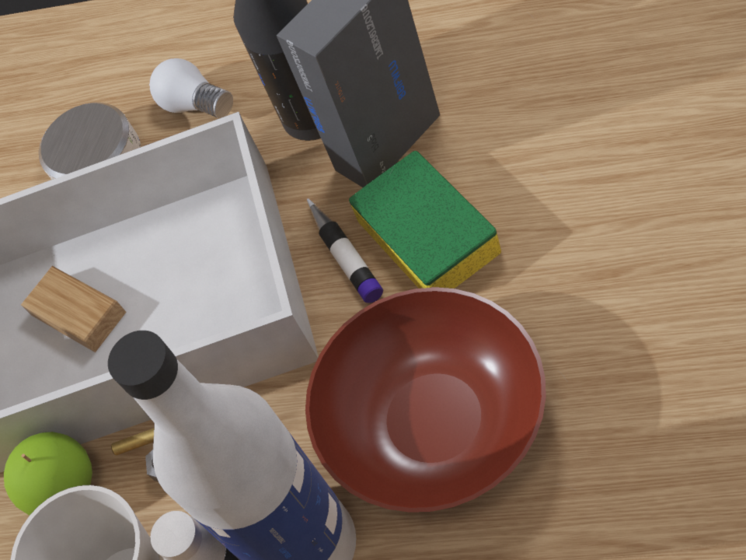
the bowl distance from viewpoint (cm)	84.6
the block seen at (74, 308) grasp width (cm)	4.4
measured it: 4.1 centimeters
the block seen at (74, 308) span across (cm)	4.1
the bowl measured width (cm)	15.9
